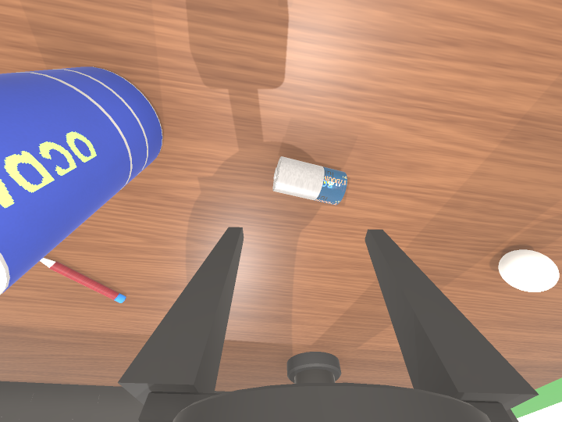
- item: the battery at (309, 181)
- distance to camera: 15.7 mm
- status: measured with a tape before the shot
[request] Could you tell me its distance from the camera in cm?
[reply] That 15.7 mm doesn't fit this picture. I'd estimate 15.7 centimeters.
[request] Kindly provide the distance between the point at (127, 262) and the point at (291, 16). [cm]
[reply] 26.1 centimeters
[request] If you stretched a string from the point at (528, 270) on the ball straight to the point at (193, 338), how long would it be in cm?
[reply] 28.8 centimeters
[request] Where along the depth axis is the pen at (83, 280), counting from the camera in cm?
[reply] 24.7 centimeters
